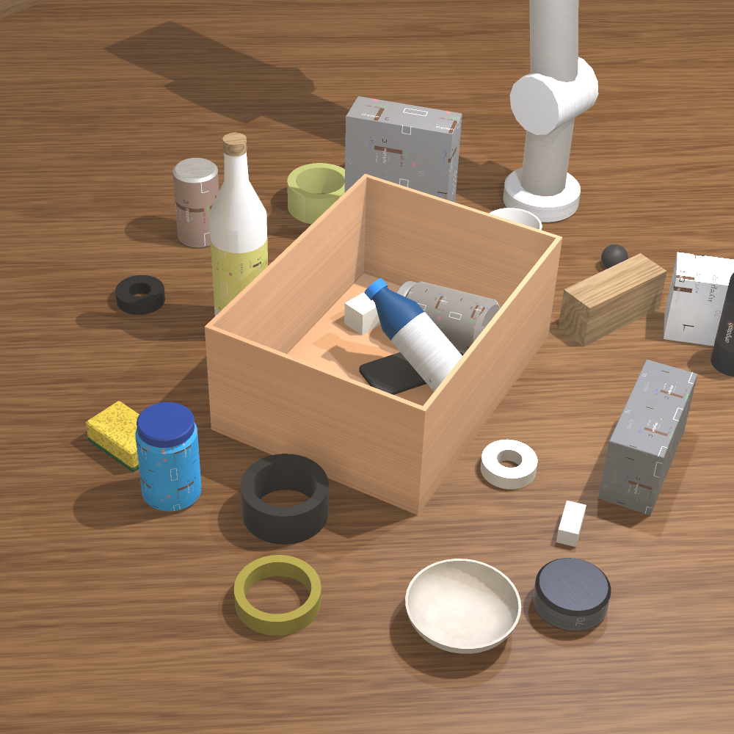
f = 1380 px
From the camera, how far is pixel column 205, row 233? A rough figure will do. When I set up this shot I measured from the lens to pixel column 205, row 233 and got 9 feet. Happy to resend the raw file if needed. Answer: 9 feet
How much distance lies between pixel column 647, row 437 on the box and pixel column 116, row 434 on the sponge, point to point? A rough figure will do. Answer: 3 feet
